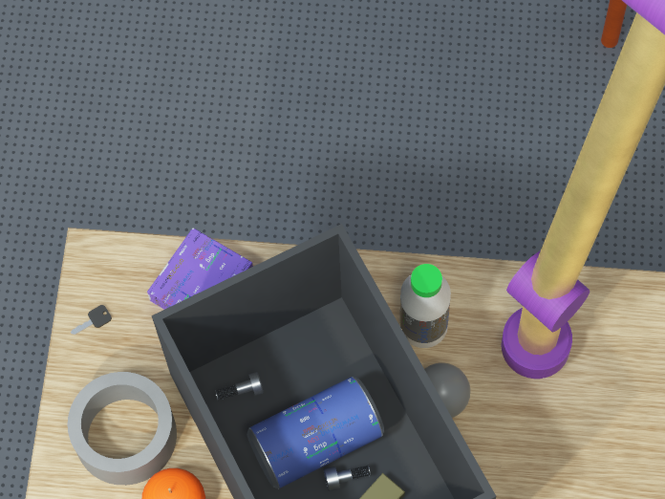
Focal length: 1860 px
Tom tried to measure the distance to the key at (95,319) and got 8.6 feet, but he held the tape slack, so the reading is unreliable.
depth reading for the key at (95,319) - 6.3 feet.
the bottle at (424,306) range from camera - 5.9 feet.
